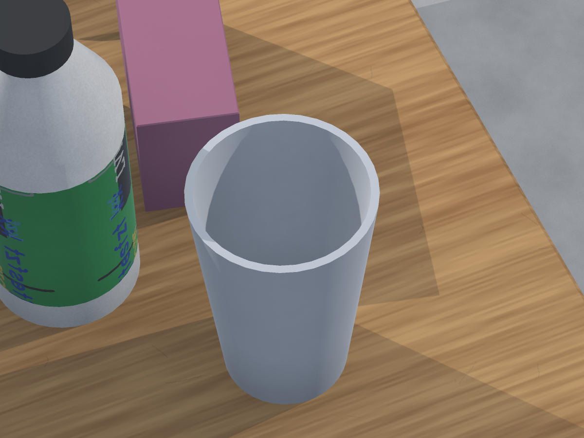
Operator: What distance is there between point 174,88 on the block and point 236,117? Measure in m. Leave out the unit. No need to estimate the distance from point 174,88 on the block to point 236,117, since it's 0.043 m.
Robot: 0.043
